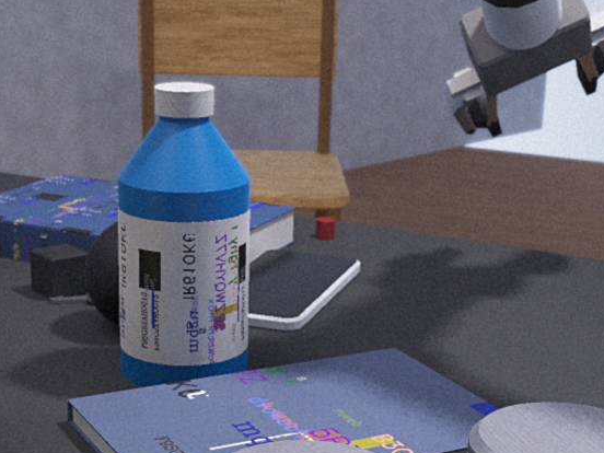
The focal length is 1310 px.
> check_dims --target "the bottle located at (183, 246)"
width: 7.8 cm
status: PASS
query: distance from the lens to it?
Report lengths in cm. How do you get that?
Physical size ≈ 7.8 cm (your figure)
Edges: (118, 234), (248, 234)
Apparent size = 248 - 118 = 130 px
Distance from the camera = focal length · physical size / apparent size = 1310 · 7.8 / 130 = 78.6 cm
